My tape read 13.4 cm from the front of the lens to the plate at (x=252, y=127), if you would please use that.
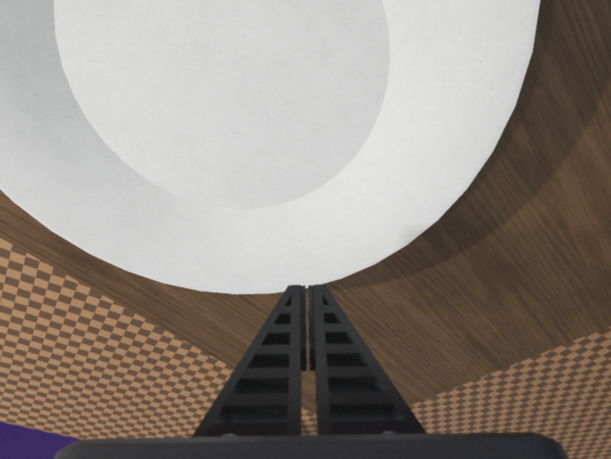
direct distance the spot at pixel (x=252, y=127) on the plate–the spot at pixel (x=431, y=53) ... 6.1 cm
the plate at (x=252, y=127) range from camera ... 13.4 cm
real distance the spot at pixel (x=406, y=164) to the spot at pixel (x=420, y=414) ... 20.4 cm
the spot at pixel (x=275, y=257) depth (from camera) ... 16.2 cm
